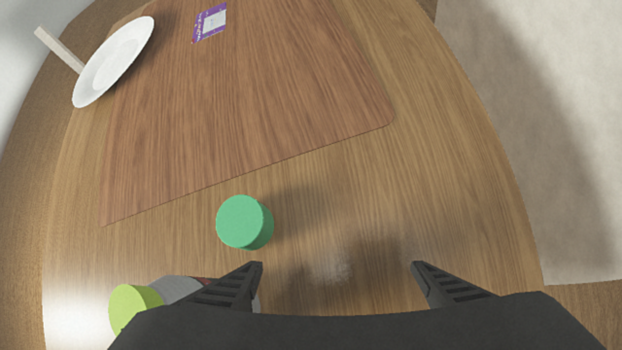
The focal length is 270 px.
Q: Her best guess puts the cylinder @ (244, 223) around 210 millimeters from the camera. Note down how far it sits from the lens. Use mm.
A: 188
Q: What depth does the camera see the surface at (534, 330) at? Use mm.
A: 25
